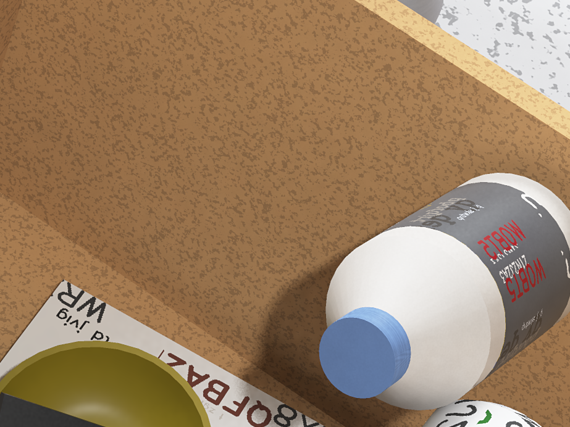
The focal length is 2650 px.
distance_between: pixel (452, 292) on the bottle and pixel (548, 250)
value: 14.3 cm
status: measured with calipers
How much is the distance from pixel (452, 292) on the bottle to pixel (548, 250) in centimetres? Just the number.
14.3
